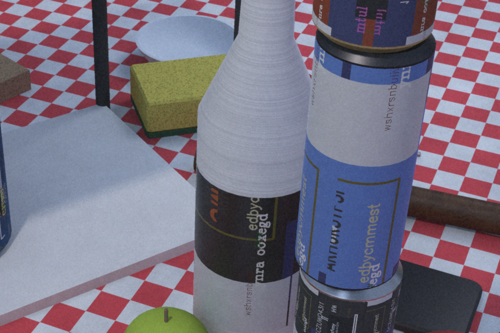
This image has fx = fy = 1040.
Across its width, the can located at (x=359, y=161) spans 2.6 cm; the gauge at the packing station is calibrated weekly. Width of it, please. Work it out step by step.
Real span: about 2.6 cm (given)
No estimate is needed, so the answer is 2.6 cm.
